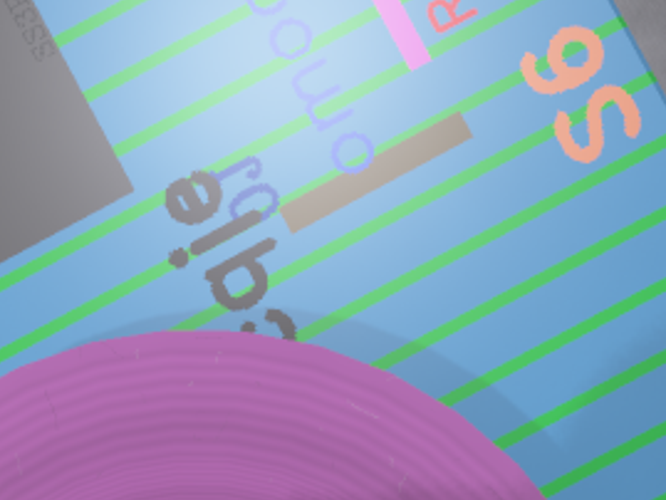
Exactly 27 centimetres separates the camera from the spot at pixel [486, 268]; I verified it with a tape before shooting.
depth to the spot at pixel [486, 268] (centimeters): 27
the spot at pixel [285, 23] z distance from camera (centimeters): 27
